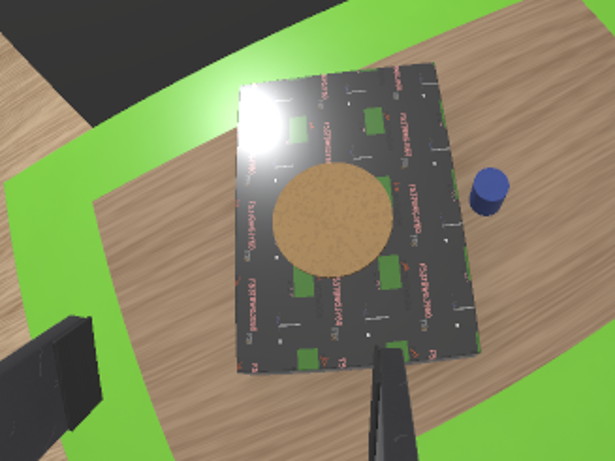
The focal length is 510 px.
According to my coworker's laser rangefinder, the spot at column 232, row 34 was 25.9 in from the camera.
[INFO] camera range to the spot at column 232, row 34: 25.9 in.
